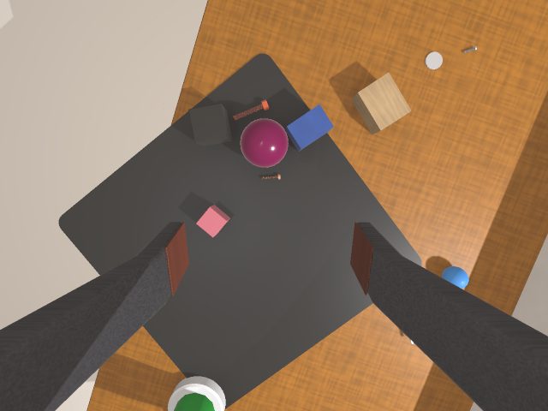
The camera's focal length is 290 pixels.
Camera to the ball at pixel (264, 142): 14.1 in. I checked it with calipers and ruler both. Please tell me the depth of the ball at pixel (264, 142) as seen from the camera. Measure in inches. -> 14.1 in.
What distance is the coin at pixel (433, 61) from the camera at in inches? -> 16.1 in.
